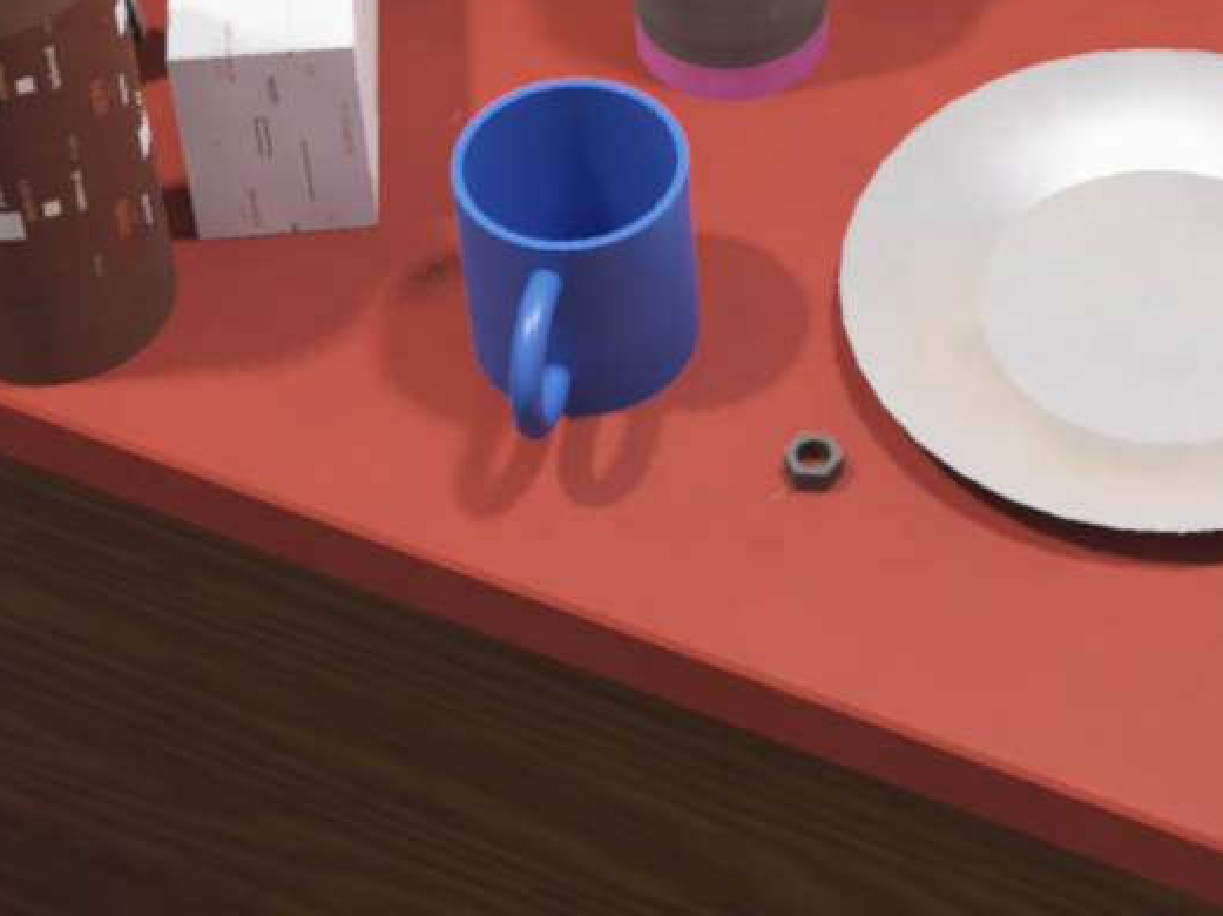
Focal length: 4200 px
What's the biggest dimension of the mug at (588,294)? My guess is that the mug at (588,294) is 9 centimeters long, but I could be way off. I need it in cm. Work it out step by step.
Distance from the camera ≈ 128.7 cm
Opposite edges: (559, 79), (600, 415)
Apparent size = √((600 - 559)² + (415 - 79)²) = 338 px
Real size = distance from the camera · apparent size / focal length = 128.7 · 338 / 4200 = 10.4 cm
